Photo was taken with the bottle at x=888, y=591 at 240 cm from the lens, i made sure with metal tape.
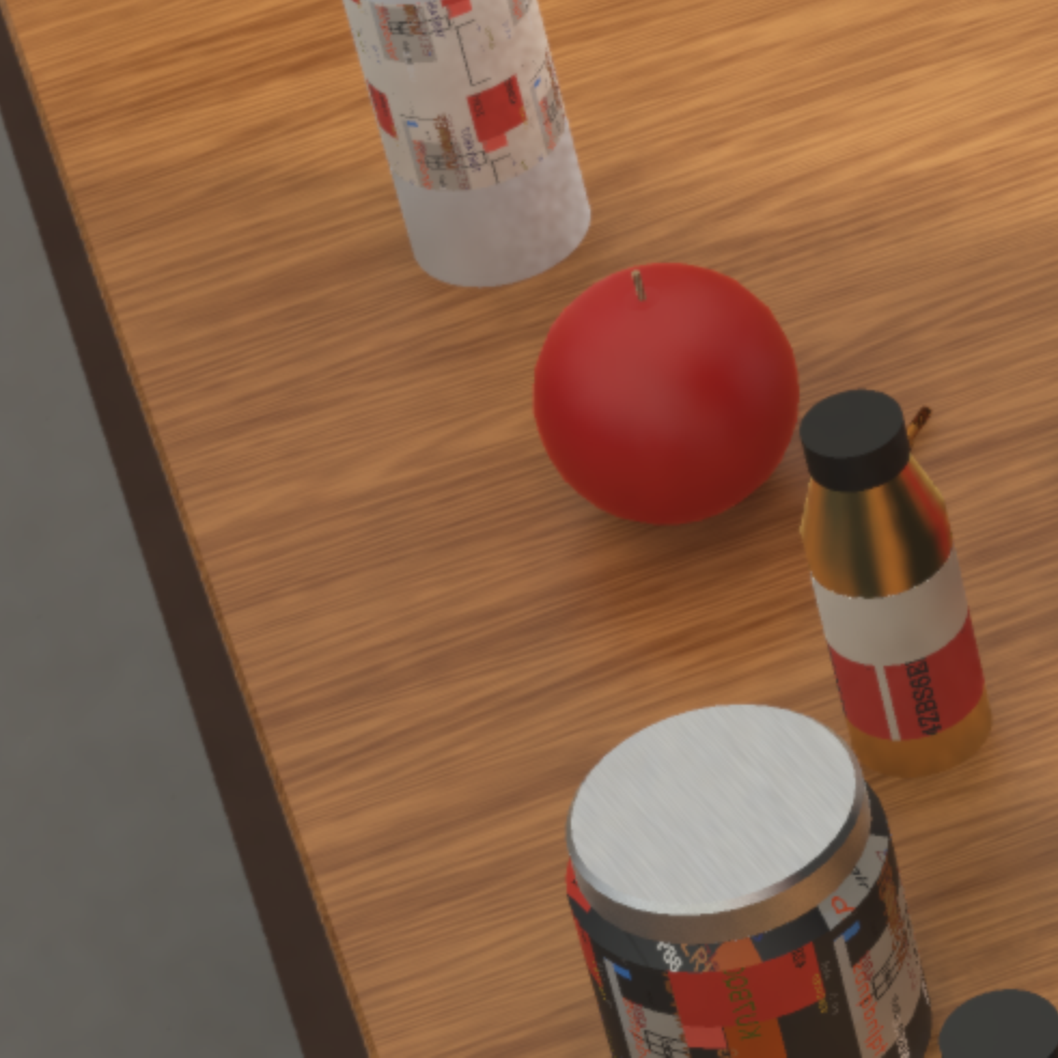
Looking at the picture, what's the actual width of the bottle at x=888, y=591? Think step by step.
Depth ≈ 240.0 cm, as given
Opposite edges: (818, 599), (957, 567)
Apparent size = sqrt((957 - 818)^2 + (599 - 567)^2) = 143 px
Focal length ≈ 6580 px
Physical size = depth * apparent size / focal length = 240.0 * 143 / 6580 = 5.2 cm
